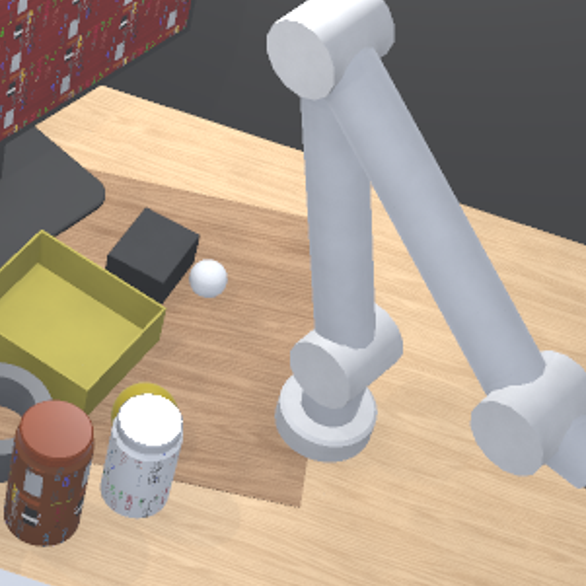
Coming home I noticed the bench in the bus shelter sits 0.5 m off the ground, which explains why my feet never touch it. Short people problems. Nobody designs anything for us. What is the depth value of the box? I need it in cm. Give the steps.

Actual size ≈ 7.2 cm
Edge pixels: (125, 235), (184, 272)
Size in the image = √((184 − 125)² + (272 − 235)²) = 70 px
Focal length ≈ 2180 px
Distance = focal length × actual size ÷ size in the image = 2180 × 7.2 ÷ 70 = 224.2 cm
